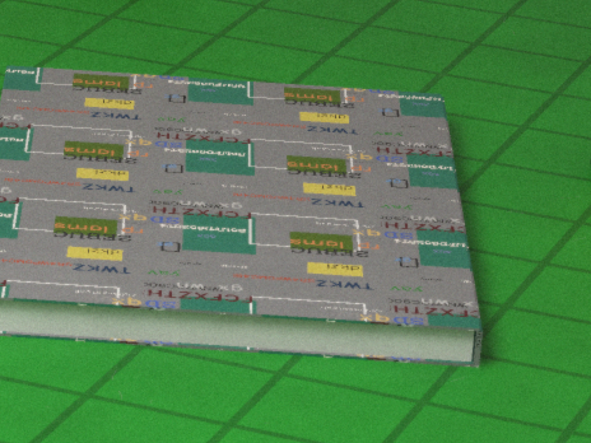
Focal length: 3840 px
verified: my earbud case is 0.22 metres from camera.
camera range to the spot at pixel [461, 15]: 1.65 metres
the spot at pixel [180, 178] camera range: 1.38 metres
